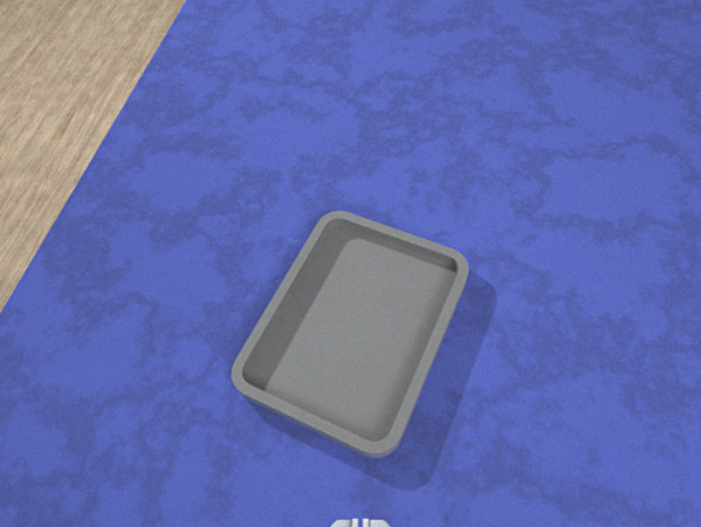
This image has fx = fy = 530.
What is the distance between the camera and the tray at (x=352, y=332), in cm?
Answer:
33.7 centimetres.
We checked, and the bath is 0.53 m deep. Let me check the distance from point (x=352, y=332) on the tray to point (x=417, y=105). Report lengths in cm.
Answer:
20.5 centimetres.
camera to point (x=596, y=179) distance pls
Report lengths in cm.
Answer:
38.5 centimetres.
